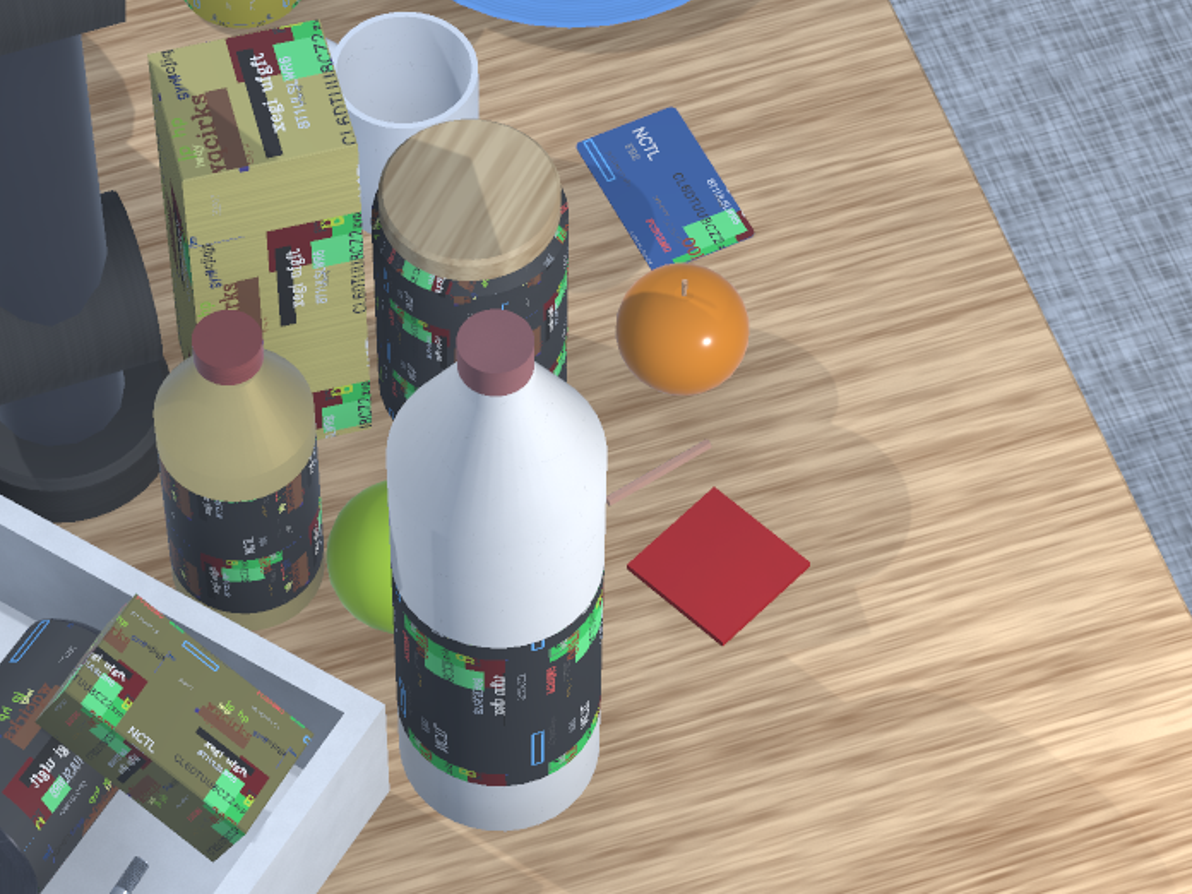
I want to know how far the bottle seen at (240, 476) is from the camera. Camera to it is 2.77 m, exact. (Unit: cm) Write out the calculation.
Distance ≈ 277.0 cm (as stated)
There's nothing to calculate: the depth is 277.0 cm.
